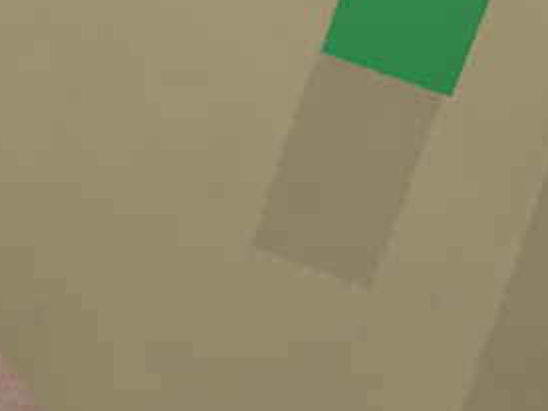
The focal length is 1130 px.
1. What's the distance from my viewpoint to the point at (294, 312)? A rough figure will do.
Somewhere near 38 cm.
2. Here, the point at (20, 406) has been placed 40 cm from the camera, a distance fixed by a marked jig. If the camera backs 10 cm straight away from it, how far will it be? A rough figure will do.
That would be 50 cm.
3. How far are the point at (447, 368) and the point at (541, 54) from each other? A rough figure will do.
I get 11 cm.
